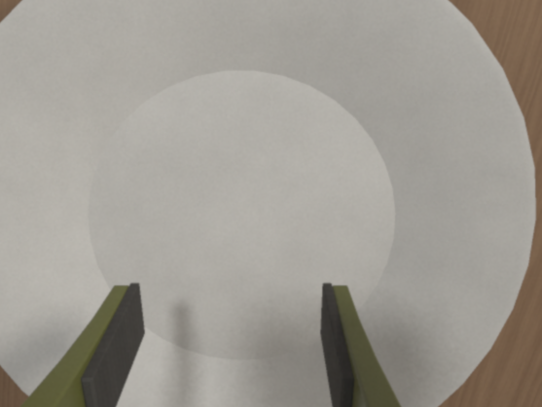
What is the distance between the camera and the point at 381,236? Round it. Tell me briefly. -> About 17 cm.
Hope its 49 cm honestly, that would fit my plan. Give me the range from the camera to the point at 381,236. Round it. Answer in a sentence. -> The point at 381,236 sits about 17 cm away.
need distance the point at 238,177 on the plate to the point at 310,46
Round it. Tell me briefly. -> 5 cm or so.
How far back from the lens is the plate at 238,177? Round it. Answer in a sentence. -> Its depth is about 17 cm.
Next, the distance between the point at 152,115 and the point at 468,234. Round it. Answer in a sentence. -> That's roughly 12 cm.
